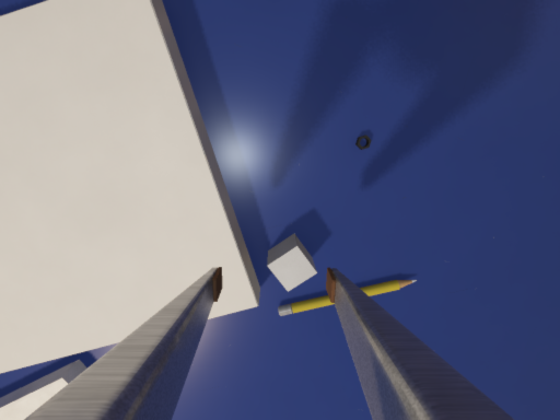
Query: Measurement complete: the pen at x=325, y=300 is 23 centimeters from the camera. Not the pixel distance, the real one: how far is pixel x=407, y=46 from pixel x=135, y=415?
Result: 24.9 centimeters
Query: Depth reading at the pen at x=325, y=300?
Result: 23 centimeters
